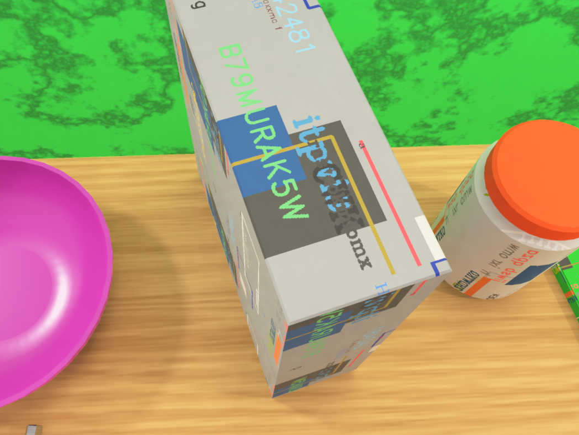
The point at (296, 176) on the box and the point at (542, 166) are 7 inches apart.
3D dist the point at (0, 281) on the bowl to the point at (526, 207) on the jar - 14 inches
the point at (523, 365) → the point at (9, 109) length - 27.7 inches
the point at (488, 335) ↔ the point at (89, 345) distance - 11.2 inches
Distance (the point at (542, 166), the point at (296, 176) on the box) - 7 inches
